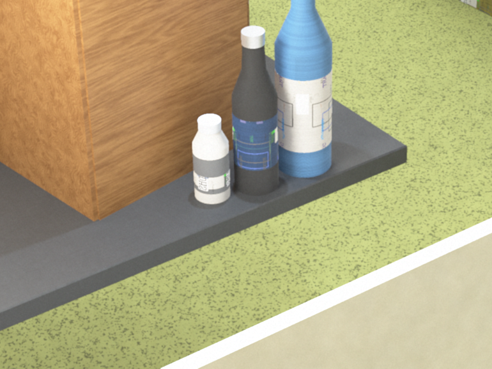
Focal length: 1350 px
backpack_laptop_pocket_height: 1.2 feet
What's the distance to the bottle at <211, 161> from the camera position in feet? Around 5.8 feet
